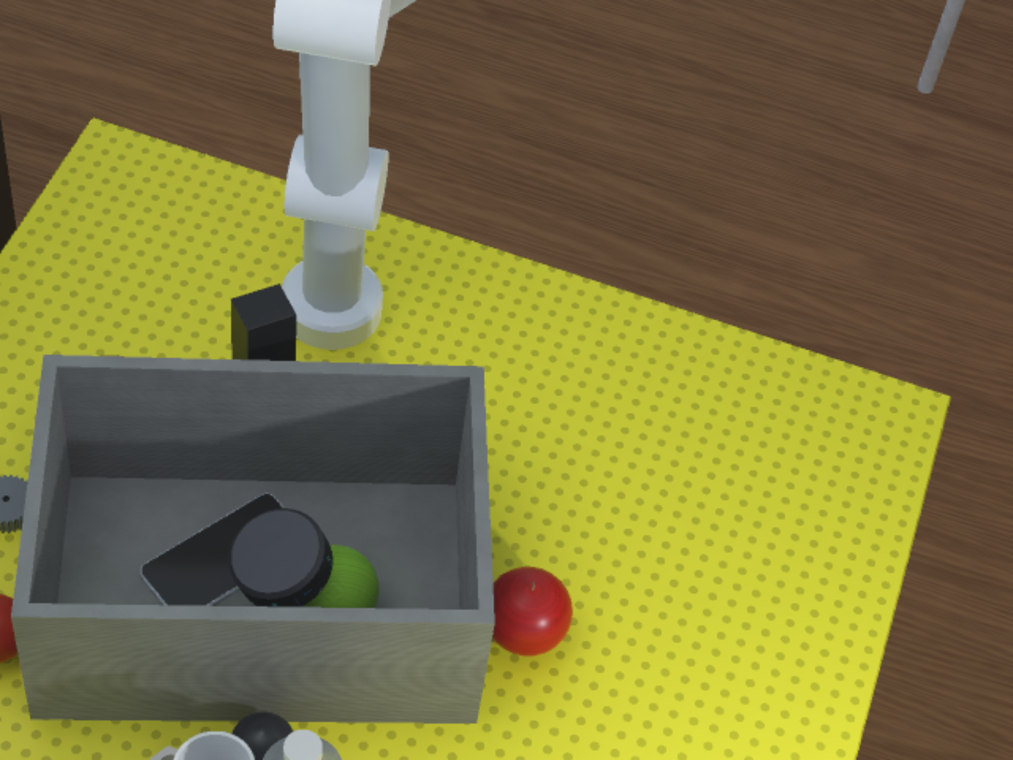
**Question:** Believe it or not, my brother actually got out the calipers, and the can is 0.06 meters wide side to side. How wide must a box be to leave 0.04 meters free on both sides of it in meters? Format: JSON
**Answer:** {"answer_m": 0.14}

